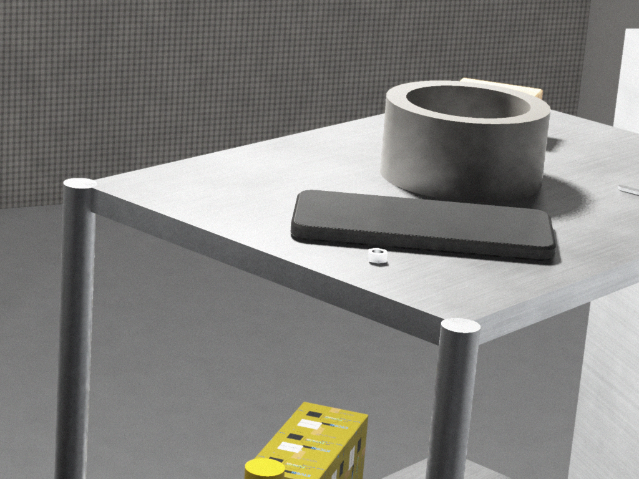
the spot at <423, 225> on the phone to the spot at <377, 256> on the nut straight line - 5 cm
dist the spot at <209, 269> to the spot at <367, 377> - 73 cm
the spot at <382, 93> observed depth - 545 cm
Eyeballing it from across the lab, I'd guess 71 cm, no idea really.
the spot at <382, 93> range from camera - 545 cm
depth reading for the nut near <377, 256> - 99 cm
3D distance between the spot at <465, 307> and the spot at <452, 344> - 4 cm
